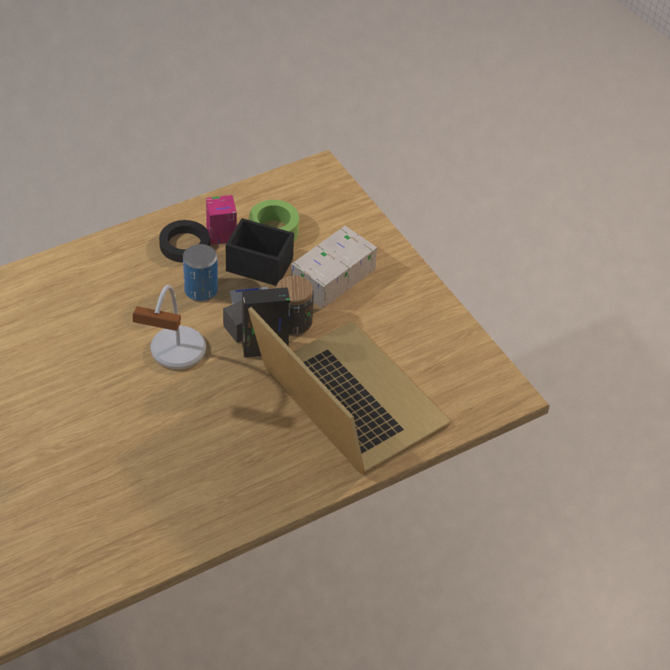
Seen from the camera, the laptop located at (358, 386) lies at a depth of 3.1 metres.
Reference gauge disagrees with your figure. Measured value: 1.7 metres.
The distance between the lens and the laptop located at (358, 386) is 1.7 metres.
